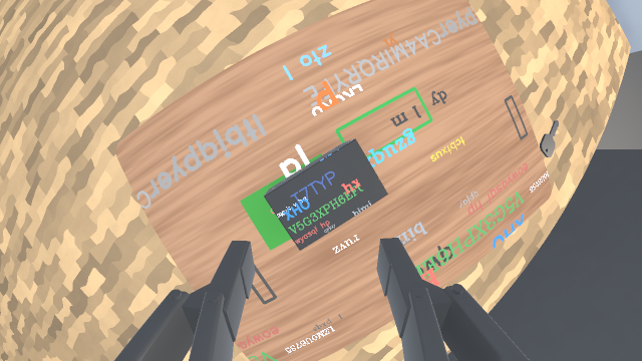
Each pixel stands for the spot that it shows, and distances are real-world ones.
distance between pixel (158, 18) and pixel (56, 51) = 13.2 cm
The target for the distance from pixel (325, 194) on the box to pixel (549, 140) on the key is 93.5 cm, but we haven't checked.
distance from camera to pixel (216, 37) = 21.6 cm
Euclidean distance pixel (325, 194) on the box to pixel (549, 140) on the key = 26.7 cm
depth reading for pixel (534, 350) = 37.2 cm
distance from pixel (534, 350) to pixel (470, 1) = 57.1 cm
